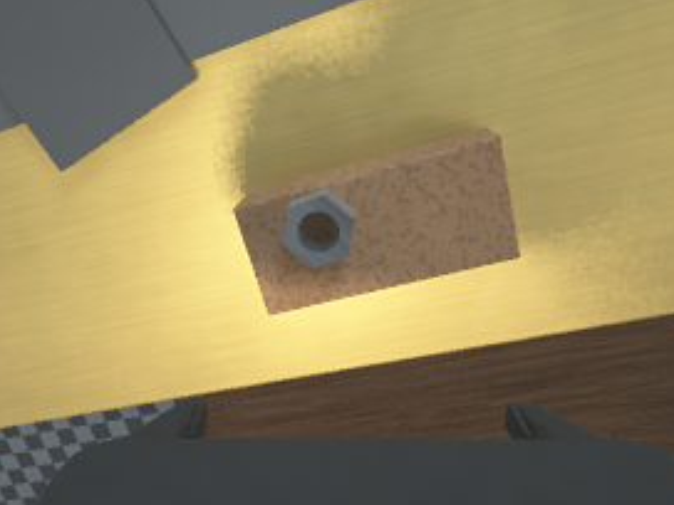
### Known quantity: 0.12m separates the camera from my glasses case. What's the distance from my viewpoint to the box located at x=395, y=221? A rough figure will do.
0.23m

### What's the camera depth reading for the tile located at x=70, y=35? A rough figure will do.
0.24m

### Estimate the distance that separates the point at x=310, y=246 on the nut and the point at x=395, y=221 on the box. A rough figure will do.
0.04m

